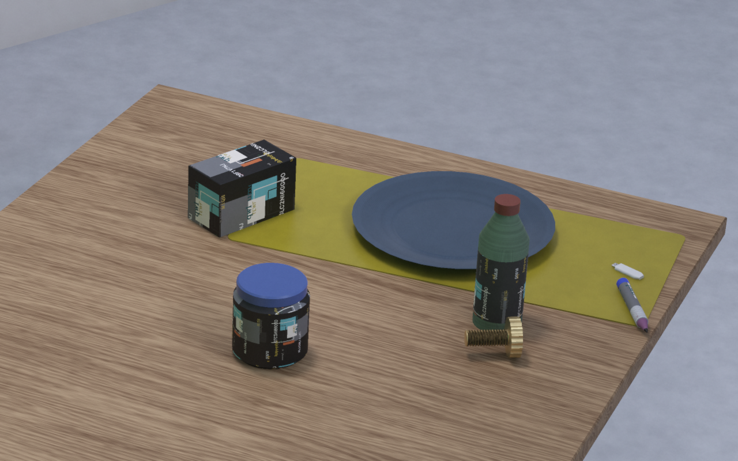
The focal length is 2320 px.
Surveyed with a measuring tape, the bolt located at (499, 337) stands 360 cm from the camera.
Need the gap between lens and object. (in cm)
In camera coordinates, the bolt located at (499, 337) has a depth of 360 cm.
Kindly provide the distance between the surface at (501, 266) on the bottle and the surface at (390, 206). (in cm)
Taking depth into account, the surface at (501, 266) on the bottle and the surface at (390, 206) are 43 cm apart.
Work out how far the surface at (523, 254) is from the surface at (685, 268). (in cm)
The straight-line distance between the surface at (523, 254) and the surface at (685, 268) is 39 cm.
